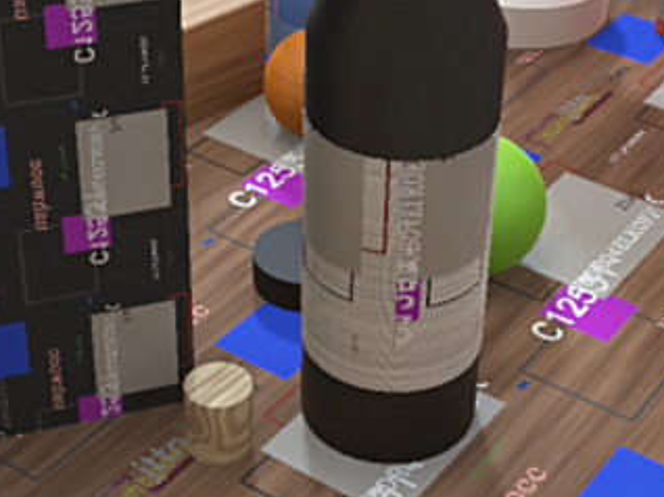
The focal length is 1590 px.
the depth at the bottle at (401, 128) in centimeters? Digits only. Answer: 57.1
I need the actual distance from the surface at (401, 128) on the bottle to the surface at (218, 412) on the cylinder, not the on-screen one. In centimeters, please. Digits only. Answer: 15.2
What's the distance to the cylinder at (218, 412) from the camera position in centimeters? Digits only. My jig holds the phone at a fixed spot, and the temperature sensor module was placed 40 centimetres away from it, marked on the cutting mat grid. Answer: 64.8
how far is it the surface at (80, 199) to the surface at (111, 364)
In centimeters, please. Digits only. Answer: 8.6
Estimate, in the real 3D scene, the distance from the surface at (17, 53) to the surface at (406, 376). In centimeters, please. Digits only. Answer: 20
